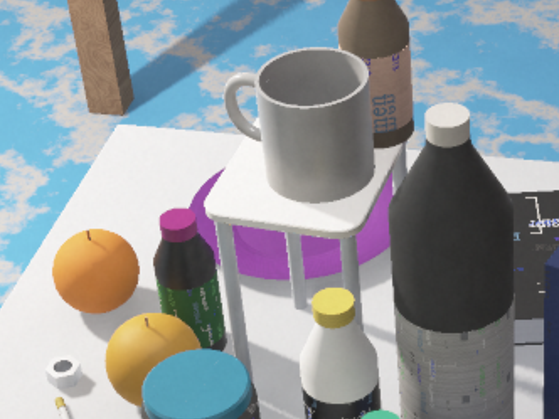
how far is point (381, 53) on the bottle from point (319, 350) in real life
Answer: approx. 0.225 m
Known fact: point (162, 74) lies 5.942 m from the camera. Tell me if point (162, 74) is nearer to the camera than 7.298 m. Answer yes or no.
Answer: yes
